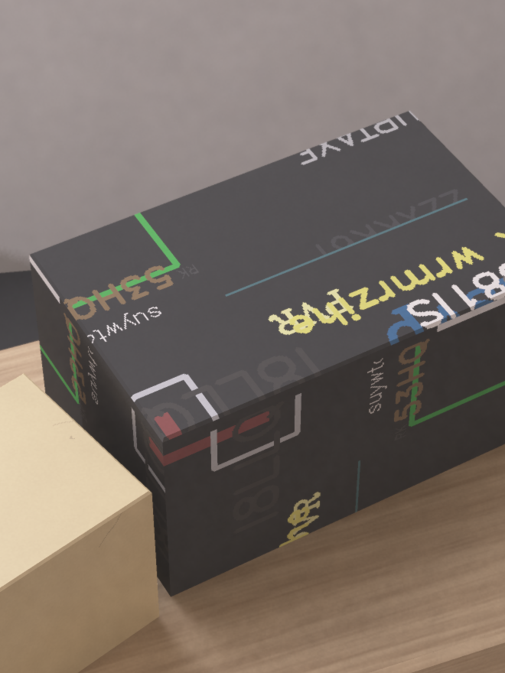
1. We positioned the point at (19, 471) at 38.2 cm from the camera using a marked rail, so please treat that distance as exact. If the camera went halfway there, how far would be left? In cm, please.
That comes to 19.1 cm.
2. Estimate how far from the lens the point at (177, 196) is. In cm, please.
The camera is 80.5 cm from the point at (177, 196).
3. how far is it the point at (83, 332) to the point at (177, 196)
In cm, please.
Straight line: 41.3 cm.
